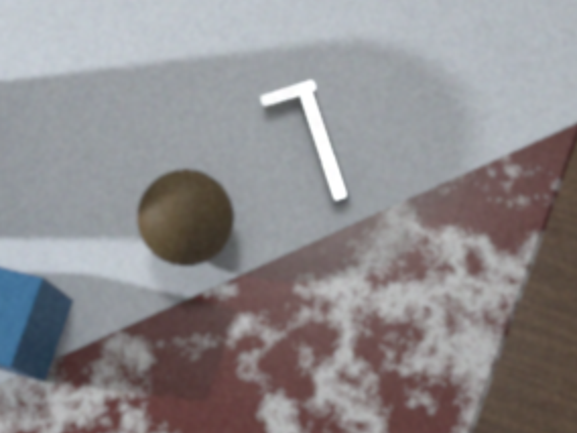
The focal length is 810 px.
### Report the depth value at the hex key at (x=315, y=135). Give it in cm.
35.3 centimetres

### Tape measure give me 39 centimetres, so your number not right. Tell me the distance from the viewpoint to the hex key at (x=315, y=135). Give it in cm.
39 centimetres

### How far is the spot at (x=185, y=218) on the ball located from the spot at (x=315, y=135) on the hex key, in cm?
8.2 centimetres

